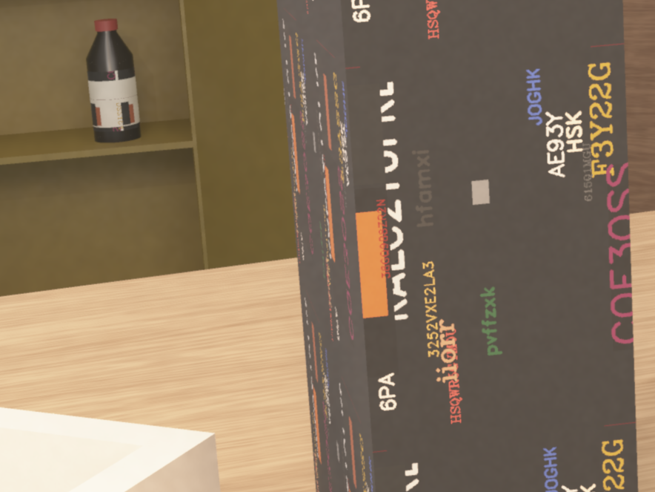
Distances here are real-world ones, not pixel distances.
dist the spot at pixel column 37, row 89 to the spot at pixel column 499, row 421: 2.004 meters
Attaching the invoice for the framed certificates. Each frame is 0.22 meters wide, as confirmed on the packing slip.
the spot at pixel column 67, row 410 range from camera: 0.639 meters
